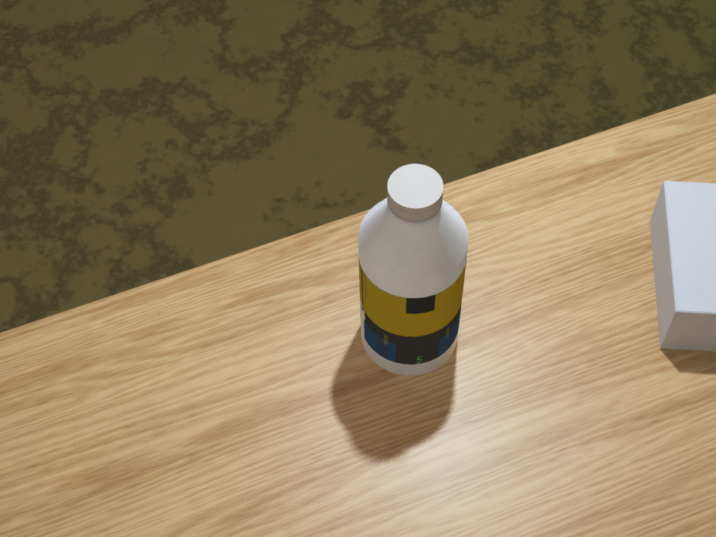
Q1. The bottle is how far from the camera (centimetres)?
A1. 62.1 cm

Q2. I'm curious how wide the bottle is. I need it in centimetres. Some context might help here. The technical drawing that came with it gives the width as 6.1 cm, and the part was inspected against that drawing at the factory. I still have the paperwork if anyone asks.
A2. 6.1 cm

